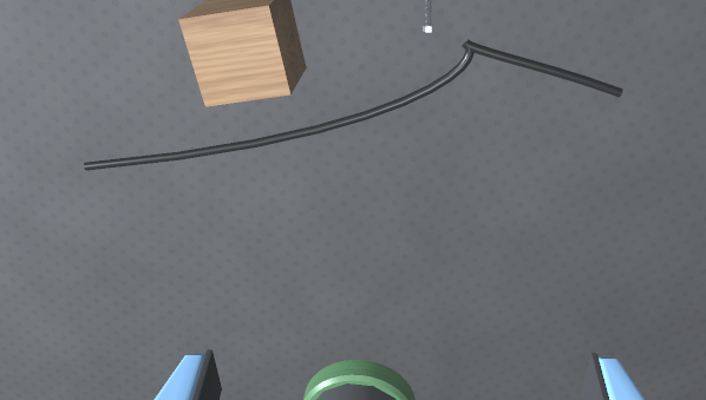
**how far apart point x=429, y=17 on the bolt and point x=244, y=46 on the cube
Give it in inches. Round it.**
approximately 4 in

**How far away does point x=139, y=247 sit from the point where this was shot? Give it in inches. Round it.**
approximately 20 in

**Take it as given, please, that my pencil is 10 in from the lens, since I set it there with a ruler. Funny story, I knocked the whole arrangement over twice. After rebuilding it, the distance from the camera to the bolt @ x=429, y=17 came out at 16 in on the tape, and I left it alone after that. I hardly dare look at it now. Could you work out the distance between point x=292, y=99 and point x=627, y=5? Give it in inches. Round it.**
approximately 8 in

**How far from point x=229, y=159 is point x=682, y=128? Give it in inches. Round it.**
approximately 12 in

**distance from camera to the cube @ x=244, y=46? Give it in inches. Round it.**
approximately 15 in

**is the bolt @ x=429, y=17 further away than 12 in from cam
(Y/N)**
Y

